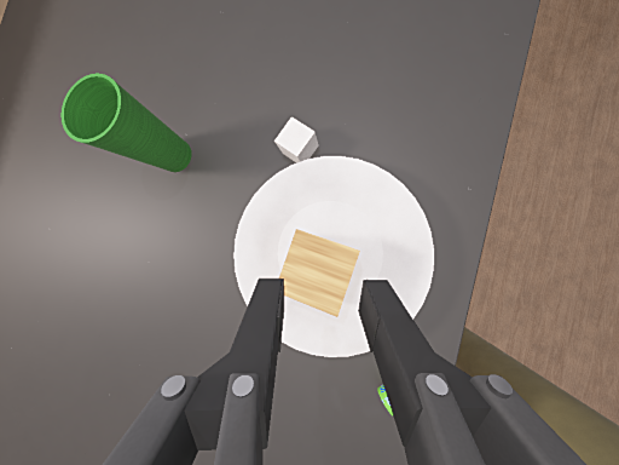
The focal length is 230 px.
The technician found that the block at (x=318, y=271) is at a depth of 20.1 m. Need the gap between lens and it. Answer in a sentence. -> It looks closer to 20.1 centimeters, so I'd double-check that 20.1 m.
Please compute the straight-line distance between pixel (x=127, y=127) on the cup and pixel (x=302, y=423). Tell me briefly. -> Around 35.6 centimeters.
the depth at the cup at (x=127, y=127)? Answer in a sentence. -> That's 21.4 centimeters.
